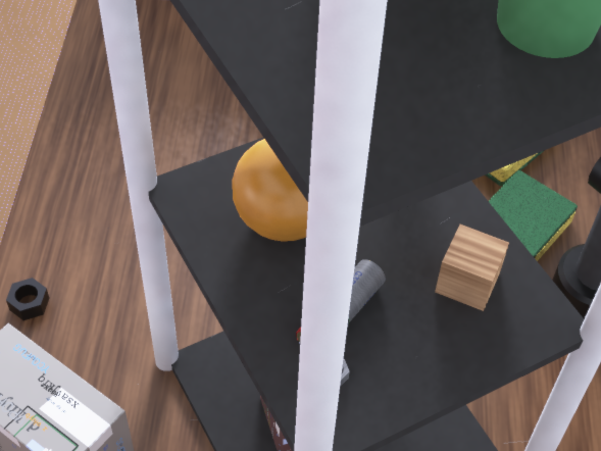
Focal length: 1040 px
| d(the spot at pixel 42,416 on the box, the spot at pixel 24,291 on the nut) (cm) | 18.4 |
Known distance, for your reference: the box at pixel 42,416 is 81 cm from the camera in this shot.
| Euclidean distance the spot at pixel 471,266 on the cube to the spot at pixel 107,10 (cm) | 27.1 |
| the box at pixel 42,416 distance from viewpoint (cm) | 81 |
